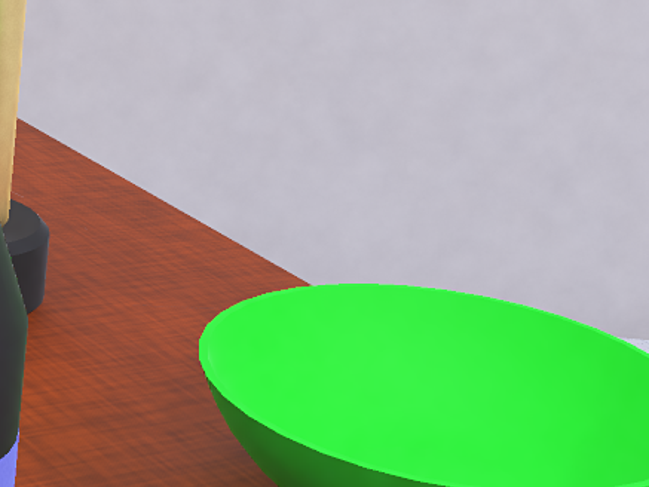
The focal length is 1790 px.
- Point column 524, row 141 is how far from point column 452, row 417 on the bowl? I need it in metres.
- About 2.594 m.
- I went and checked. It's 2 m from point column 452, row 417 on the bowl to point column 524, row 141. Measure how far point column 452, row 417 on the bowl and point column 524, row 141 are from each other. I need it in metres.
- 2 m.
